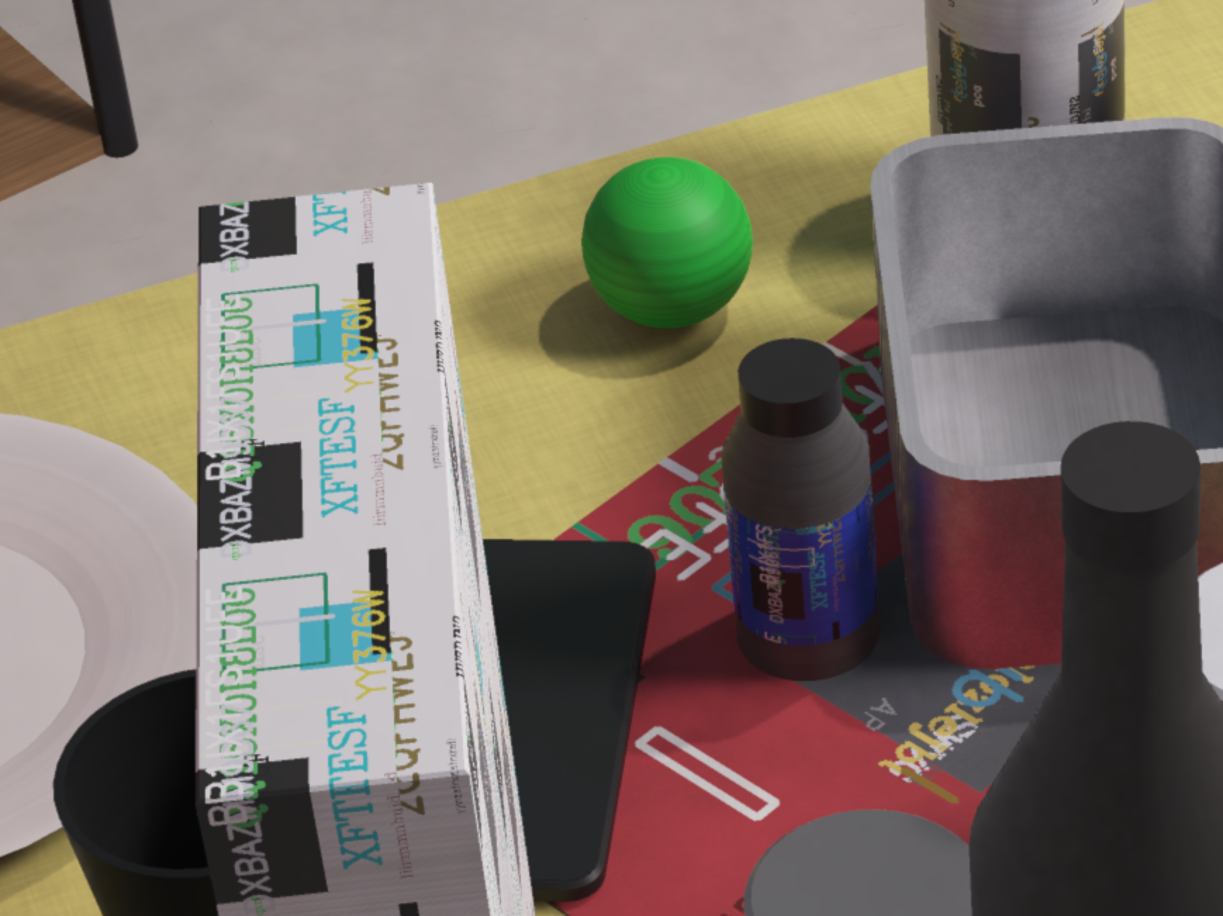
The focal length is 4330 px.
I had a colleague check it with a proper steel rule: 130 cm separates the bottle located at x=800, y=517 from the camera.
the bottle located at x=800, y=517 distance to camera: 130 cm.
